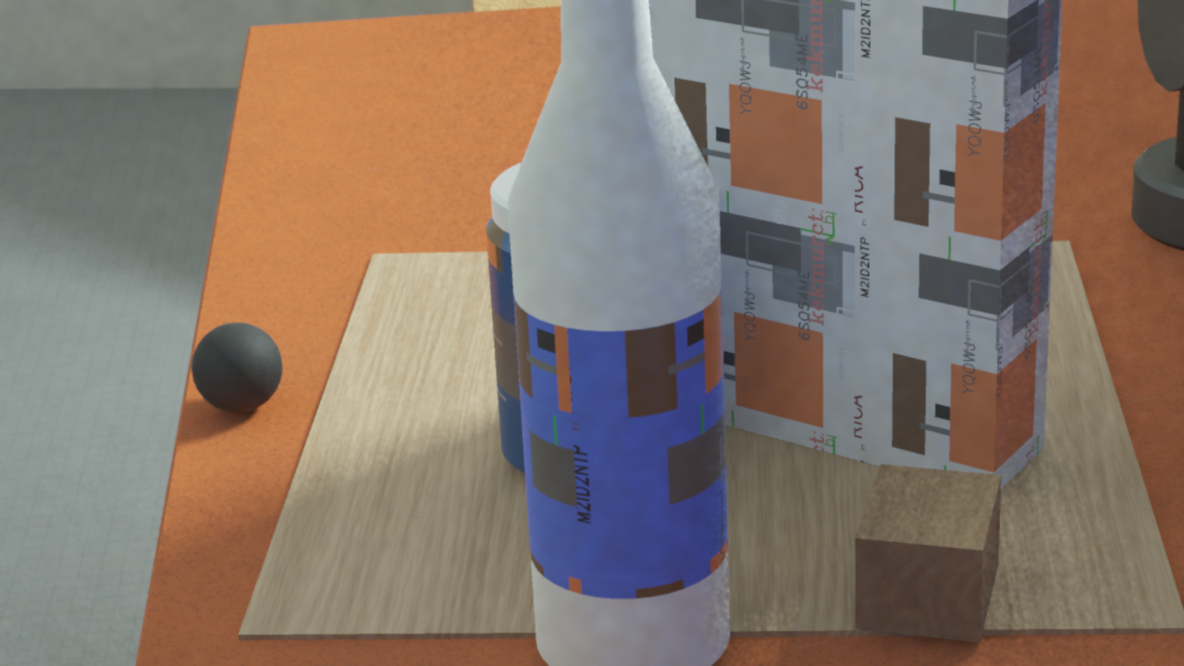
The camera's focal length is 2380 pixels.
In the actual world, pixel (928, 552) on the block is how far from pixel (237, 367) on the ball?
The straight-line distance between pixel (928, 552) on the block and pixel (237, 367) on the ball is 14.2 inches.
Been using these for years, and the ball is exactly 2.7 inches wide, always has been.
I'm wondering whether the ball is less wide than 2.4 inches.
No
